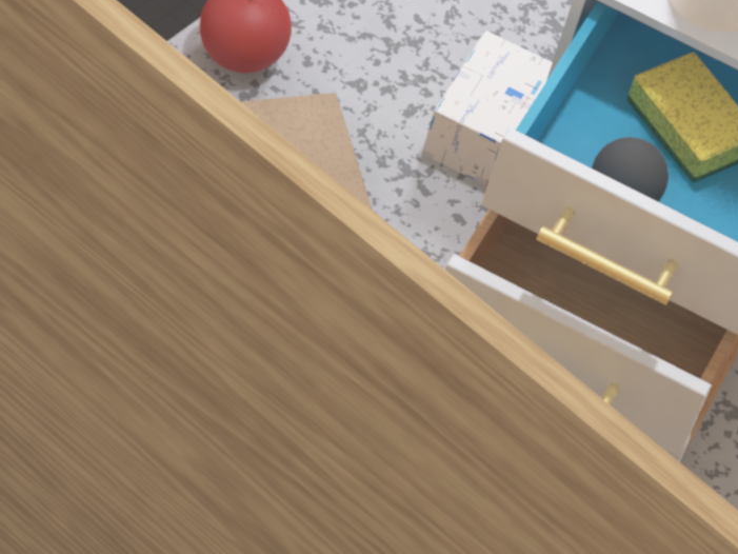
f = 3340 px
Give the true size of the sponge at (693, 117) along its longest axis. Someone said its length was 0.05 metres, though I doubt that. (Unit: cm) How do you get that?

Distance from the camera ≈ 249.3 cm
Endpoints: (654, 67), (732, 165)
Size in pixels = √((732 − 654)² + (165 − 67)²) = 125 px
Real size = distance from the camera × size in pixels / focal length = 249.3 × 125 / 3340 = 9.3 cm
